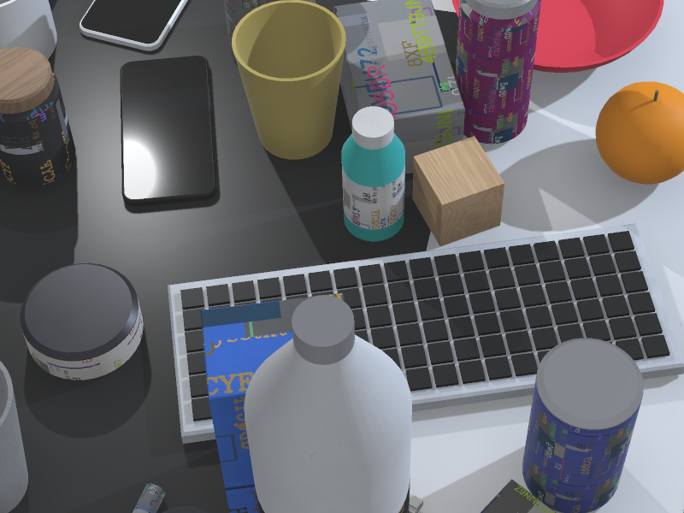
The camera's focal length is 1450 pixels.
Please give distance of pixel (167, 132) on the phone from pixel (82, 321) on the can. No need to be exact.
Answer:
~8 inches
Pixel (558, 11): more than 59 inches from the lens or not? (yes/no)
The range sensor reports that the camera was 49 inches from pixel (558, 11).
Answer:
No.
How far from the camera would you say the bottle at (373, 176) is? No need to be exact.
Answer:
That's 41 inches.
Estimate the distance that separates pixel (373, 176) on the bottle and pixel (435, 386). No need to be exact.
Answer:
I get 6 inches.
